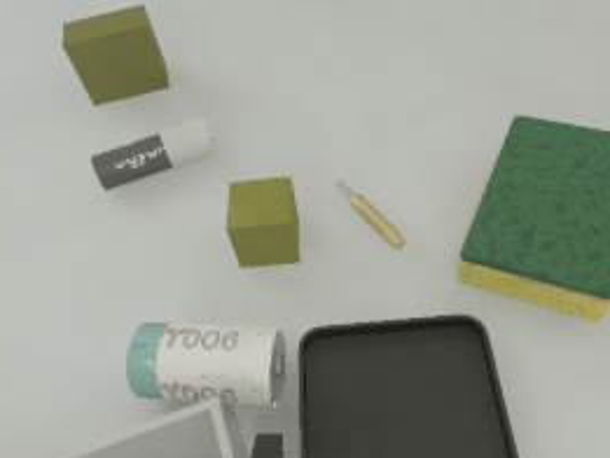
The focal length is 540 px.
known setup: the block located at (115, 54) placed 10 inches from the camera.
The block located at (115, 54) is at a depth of 10 inches.
